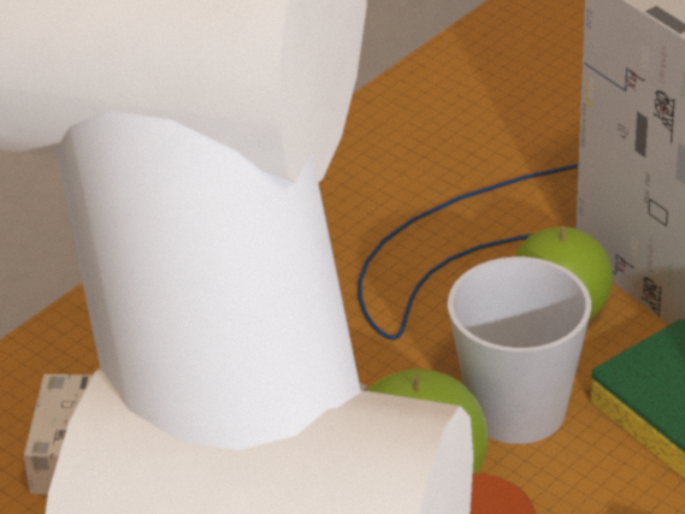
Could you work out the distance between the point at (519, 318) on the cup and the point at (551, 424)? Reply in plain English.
It comes to 0.066 metres.
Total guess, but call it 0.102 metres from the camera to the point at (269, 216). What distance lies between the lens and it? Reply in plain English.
I'd estimate 0.701 metres.
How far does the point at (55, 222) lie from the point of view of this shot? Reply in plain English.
Depth: 2.649 metres.
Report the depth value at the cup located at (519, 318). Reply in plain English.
Roughly 1.36 metres.
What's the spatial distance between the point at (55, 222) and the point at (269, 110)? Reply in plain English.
My estimate is 1.991 metres.
